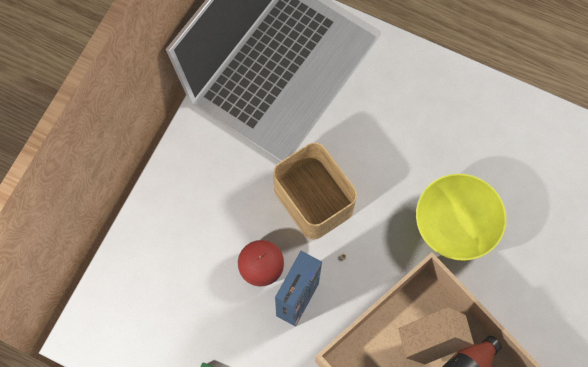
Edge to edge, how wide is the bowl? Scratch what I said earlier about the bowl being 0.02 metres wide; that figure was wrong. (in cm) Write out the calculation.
Distance from the camera ≈ 162.4 cm
Edges: (416, 216), (506, 216)
Size in pixels = 506 − 416 = 90 px
Focal length ≈ 940 px
Physical size = distance from the camera × size in pixels ÷ focal length = 162.4 × 90 ÷ 940 = 15.5 cm
